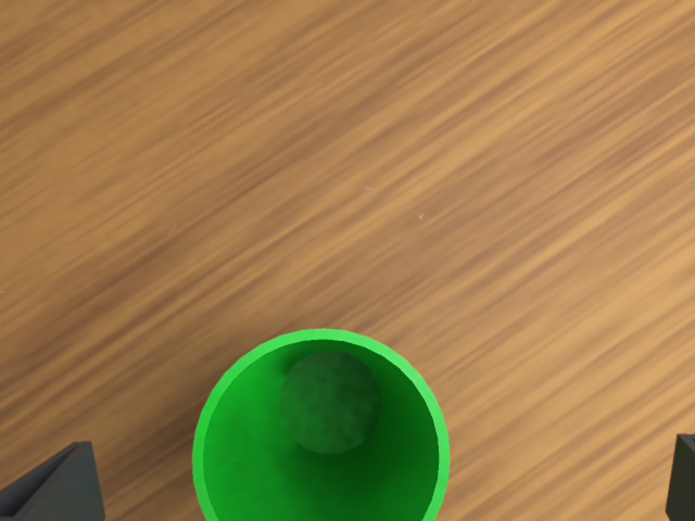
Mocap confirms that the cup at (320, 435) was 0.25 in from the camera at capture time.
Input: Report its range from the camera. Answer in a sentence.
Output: It looks closer to 11.2 in, so I'd double-check that 0.25 in.
